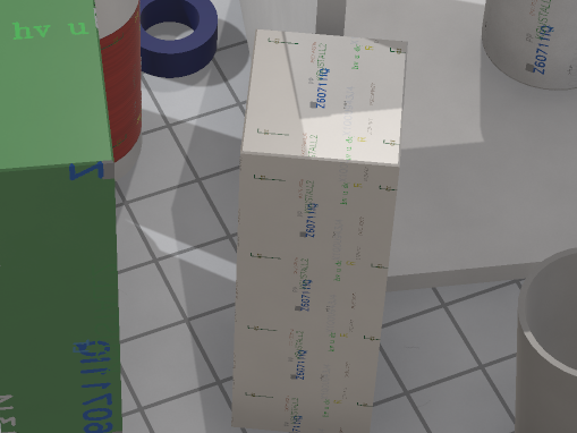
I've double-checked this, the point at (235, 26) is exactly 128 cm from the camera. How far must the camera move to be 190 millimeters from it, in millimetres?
1090 millimeters.
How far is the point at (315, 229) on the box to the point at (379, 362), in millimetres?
~164 millimeters.
